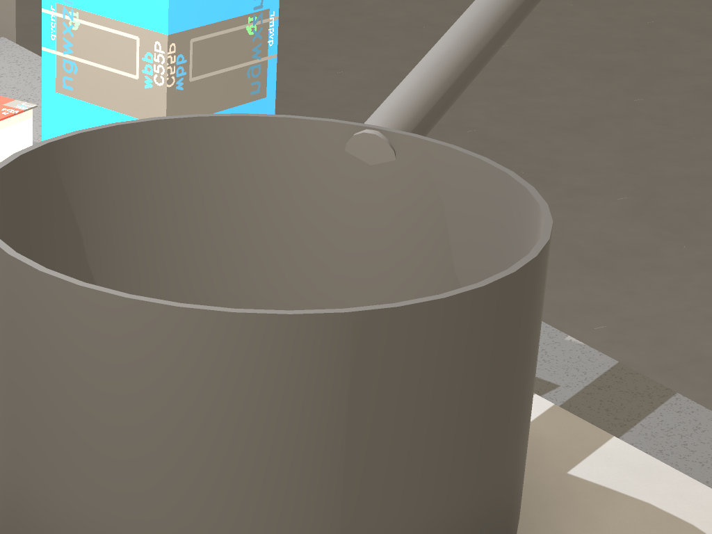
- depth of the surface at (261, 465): 74.4 cm
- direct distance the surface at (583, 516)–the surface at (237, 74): 24.6 cm
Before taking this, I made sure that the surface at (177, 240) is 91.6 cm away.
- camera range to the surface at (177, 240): 91.6 cm
